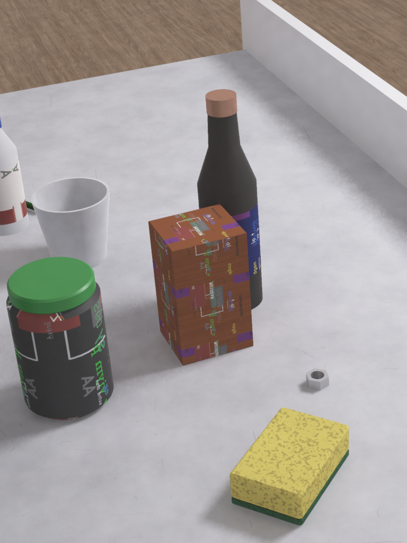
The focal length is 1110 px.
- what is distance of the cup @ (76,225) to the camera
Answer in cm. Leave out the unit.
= 121.8
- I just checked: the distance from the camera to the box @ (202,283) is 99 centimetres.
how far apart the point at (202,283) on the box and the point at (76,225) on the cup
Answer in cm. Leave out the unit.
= 21.6
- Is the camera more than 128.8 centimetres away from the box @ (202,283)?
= No
